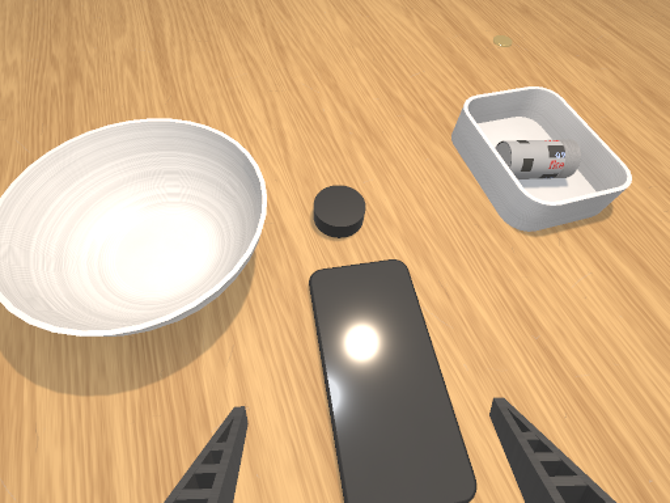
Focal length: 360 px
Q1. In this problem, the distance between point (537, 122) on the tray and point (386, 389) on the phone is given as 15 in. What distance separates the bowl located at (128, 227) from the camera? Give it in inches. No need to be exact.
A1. ~13 in.

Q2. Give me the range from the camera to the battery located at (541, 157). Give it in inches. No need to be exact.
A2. ~14 in.

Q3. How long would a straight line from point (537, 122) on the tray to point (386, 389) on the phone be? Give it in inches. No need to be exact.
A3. 15 in.

